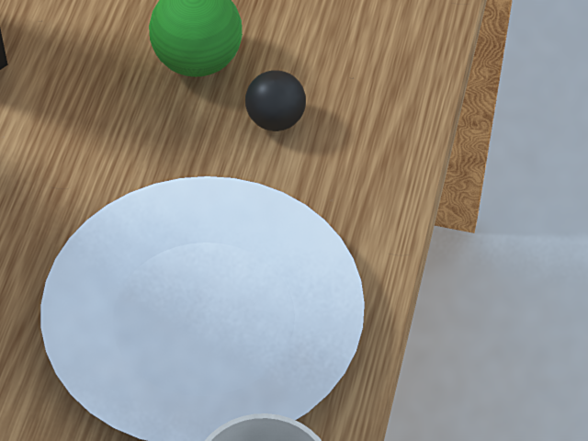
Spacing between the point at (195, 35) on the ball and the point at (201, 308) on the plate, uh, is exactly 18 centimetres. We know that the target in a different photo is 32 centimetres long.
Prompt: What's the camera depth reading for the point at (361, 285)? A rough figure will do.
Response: Approximately 95 centimetres

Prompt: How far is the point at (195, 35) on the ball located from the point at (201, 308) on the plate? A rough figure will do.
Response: 18 centimetres

